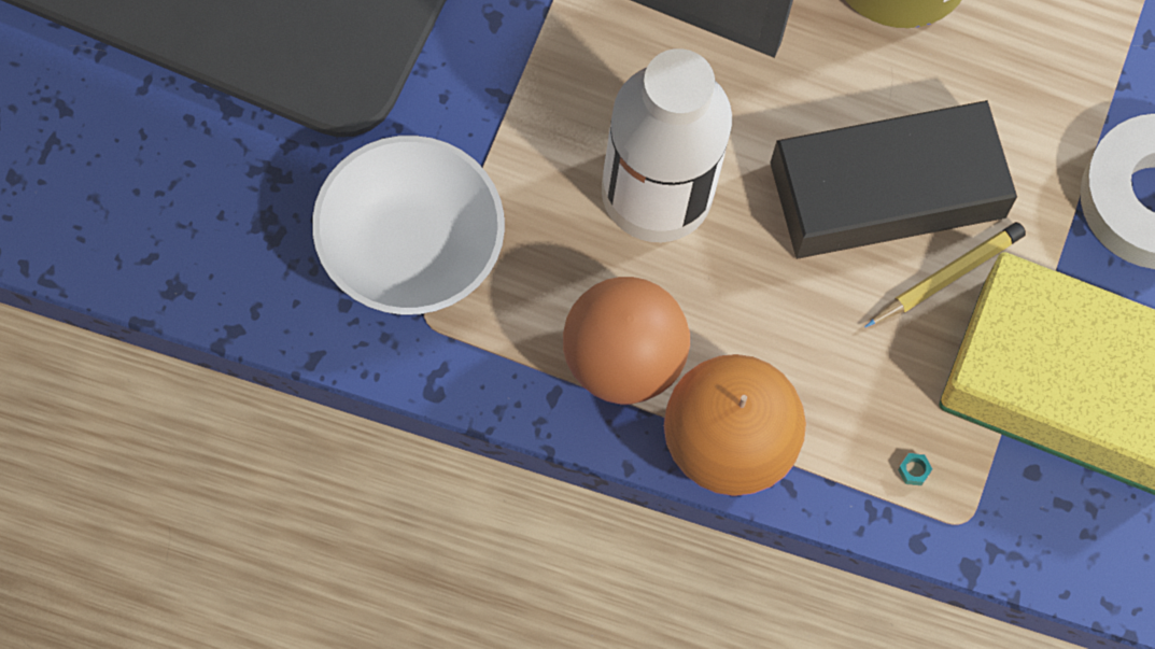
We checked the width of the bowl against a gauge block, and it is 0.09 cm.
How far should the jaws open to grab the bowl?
I think there's been a mix-up: it looks like 0.09 metres, not 0.09 cm.
